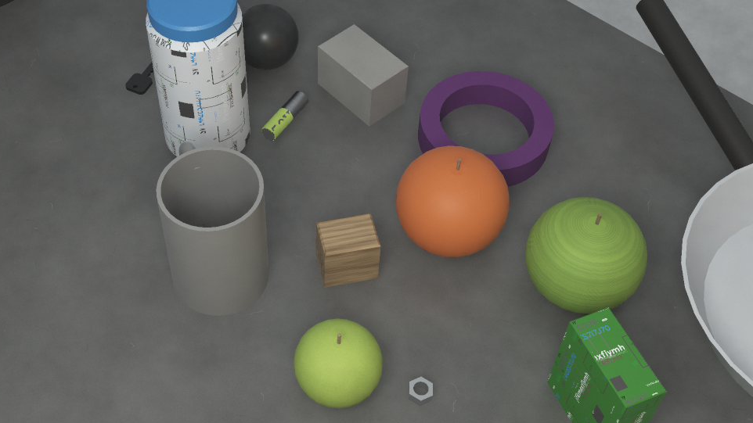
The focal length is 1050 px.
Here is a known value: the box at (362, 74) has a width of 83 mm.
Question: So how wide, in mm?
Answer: 83 mm

